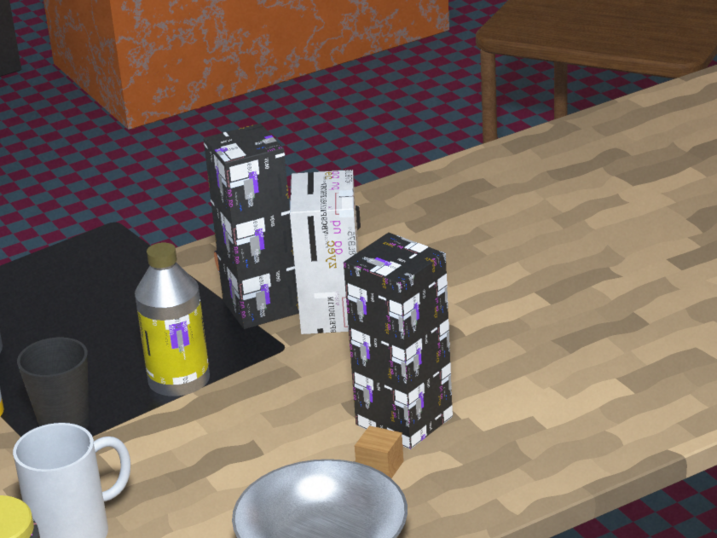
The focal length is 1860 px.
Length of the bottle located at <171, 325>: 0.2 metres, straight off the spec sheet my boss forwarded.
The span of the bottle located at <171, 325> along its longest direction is 0.2 metres.
